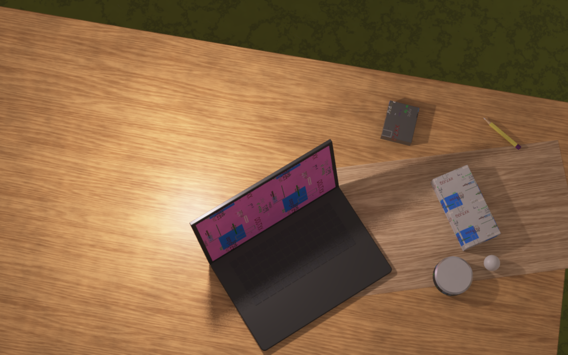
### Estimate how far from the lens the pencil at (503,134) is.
Its depth is about 2.27 meters.

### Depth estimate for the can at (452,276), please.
Estimated at 2.16 meters.

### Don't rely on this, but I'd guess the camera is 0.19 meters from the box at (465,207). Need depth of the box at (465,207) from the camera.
Roughly 2.2 meters from the viewpoint.

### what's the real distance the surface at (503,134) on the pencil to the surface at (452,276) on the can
Roughly 0.36 meters.

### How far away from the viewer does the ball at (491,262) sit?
2.17 meters.

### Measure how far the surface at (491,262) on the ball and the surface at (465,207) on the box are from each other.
Just about 0.14 meters.

